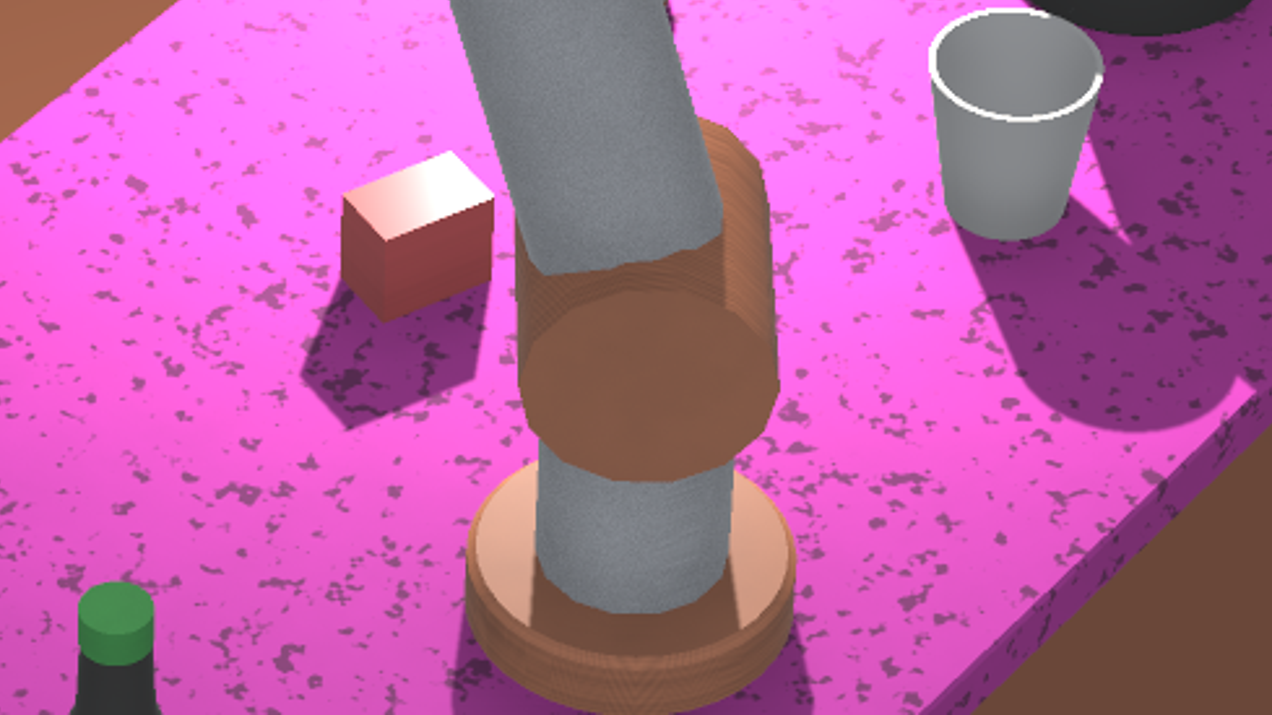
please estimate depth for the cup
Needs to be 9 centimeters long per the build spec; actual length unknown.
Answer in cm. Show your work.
Real size ≈ 10.3 cm
Endpoints: (1015, 9), (1015, 237)
Apparent size = 237 - 9 = 228 px
Focal length ≈ 8920 px
Distance = focal length × real size / apparent size = 8920 × 10.3 / 228 = 403.0 cm
